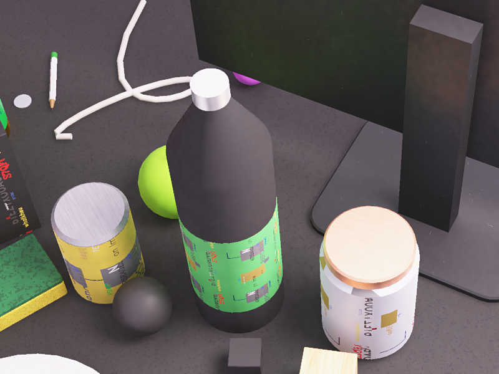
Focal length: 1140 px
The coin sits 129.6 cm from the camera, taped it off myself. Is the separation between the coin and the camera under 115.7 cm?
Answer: no
